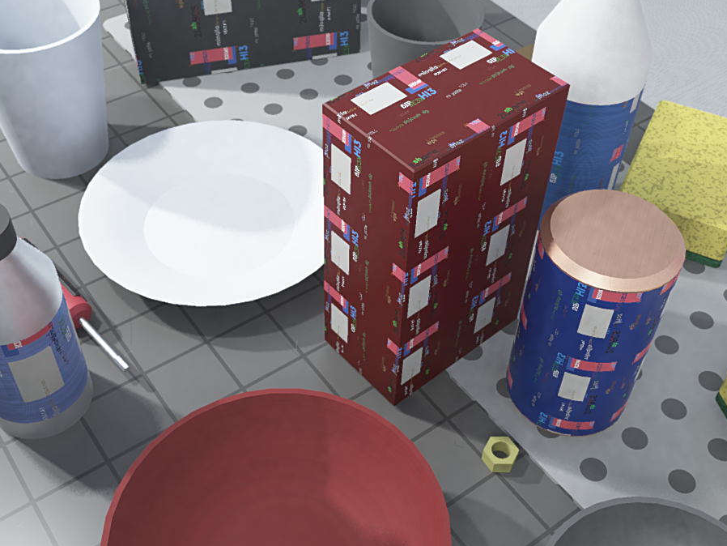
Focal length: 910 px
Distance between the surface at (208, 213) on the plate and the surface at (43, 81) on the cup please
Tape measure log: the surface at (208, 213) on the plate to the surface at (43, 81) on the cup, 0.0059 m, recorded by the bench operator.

Roughly 0.126 m. The 0.0059 m figure must have the wrong number or unit.

